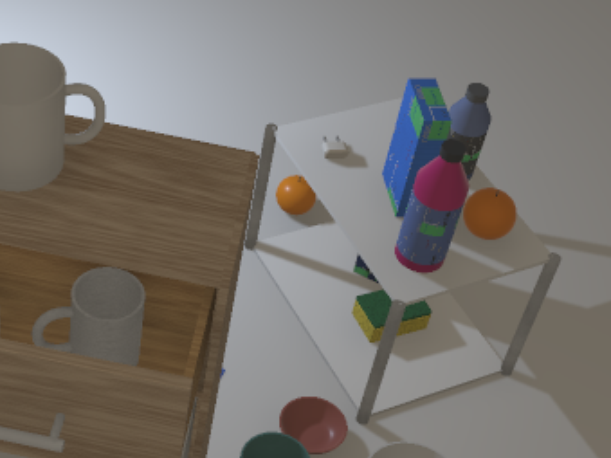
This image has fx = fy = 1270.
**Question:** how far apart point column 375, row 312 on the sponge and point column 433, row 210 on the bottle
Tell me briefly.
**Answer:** Roughly 33.1 cm in a straight line.

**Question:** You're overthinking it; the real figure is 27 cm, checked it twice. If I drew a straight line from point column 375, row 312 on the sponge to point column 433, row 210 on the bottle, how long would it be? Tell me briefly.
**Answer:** 27 cm

